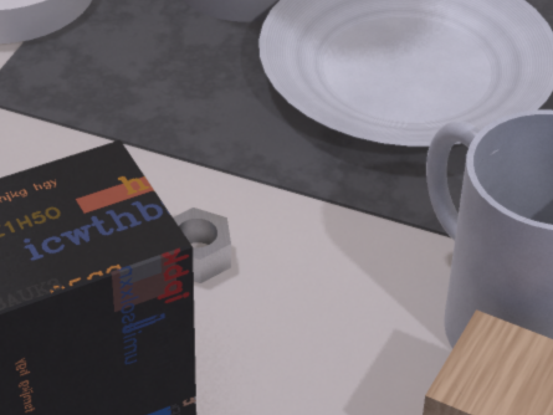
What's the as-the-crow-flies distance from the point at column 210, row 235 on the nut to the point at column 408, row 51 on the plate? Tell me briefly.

roughly 18.8 cm

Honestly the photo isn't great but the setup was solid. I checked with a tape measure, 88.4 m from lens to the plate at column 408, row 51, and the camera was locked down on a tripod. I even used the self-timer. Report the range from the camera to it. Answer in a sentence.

About 88.4 cm, going by the photo. Is 88.4 m a typo?

